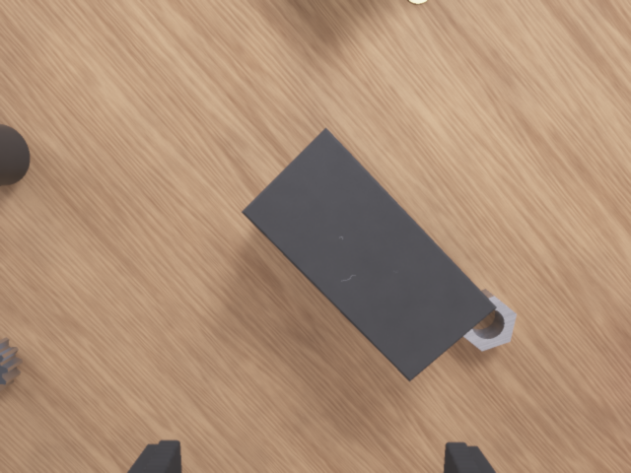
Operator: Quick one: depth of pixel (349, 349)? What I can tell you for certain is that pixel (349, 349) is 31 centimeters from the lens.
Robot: 31 centimeters
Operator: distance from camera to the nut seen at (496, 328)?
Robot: 29.3 centimeters
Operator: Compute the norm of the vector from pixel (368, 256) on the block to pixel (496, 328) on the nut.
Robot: 13.1 centimeters
